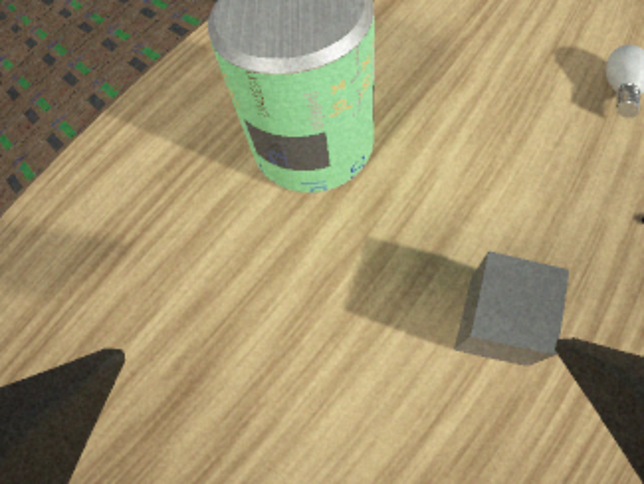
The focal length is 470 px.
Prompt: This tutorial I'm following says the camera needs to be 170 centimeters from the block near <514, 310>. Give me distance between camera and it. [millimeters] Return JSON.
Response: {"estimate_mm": 198}

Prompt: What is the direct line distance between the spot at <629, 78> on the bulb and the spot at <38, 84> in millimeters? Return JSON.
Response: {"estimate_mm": 1820}

